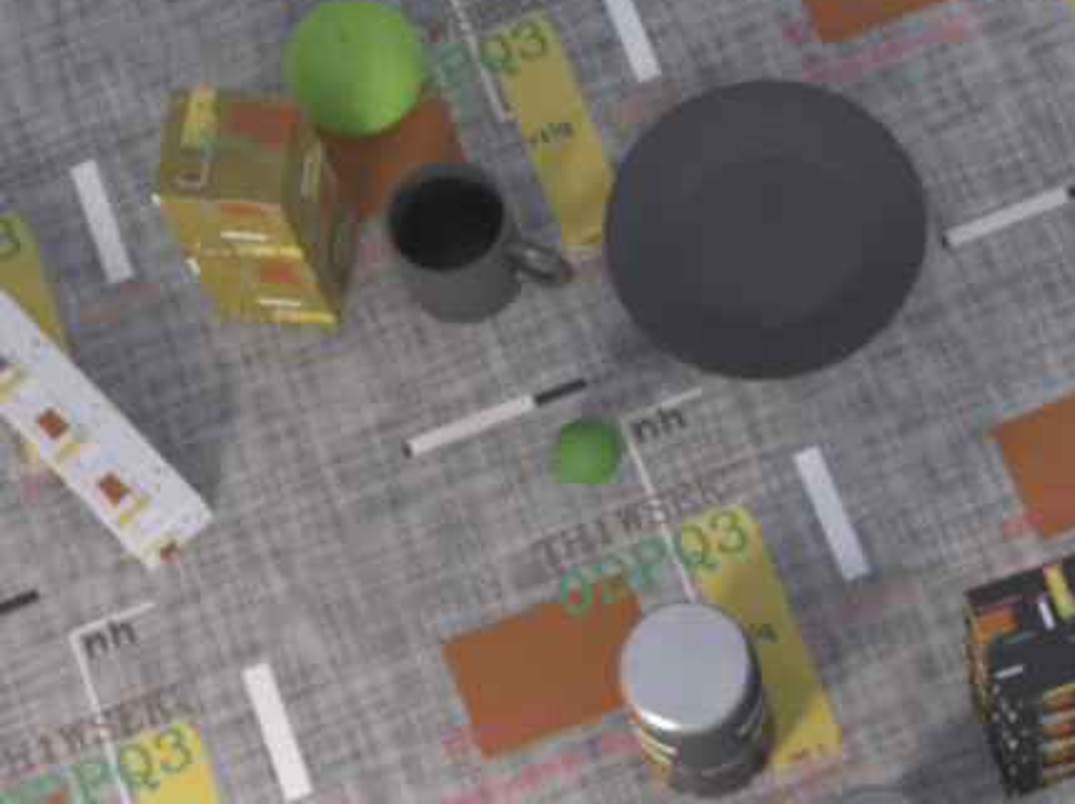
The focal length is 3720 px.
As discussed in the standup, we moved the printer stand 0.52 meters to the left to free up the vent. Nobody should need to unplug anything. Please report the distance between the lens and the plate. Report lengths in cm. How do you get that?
Physical span ≈ 18.9 cm
Opposite edges: (605, 230), (925, 230)
Span in the image = 925 − 605 = 320 px
Depth = focal length × physical span ÷ span in the image = 3720 × 18.9 ÷ 320 = 219.7 cm
